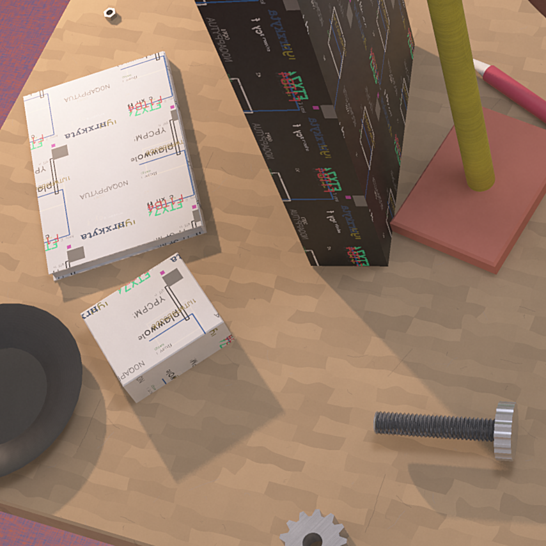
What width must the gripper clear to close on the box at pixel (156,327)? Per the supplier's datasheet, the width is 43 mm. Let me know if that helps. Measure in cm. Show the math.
Actual size ≈ 4.3 cm (your figure)
There's nothing to calculate: the width is 4.3 cm.
